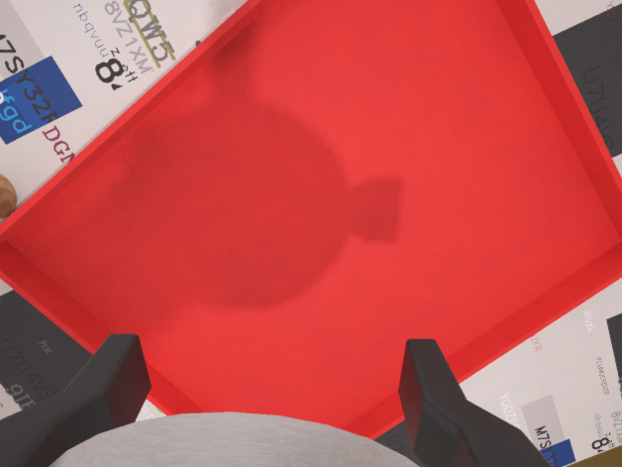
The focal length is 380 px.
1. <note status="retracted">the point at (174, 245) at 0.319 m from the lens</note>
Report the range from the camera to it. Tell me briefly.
Relative to the camera, the point at (174, 245) sits at a depth of 0.231 m.
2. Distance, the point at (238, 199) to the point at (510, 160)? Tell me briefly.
A string stretched from the point at (238, 199) to the point at (510, 160) would measure 0.166 m.
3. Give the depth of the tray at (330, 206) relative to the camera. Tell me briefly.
Along the camera's viewing axis, the tray at (330, 206) is 0.23 m out.
